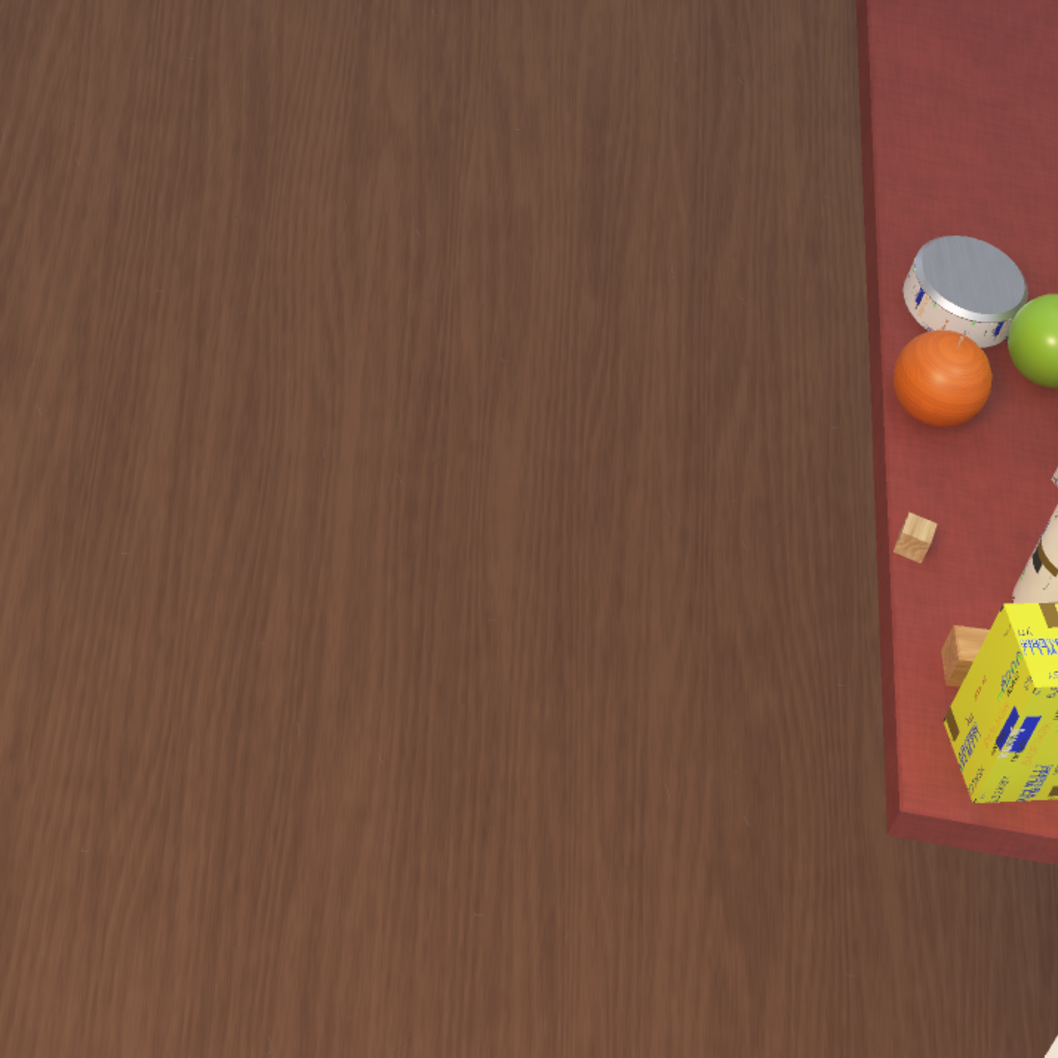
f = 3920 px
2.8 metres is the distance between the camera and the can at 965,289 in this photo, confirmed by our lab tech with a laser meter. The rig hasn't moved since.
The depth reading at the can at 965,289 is 2.8 metres.
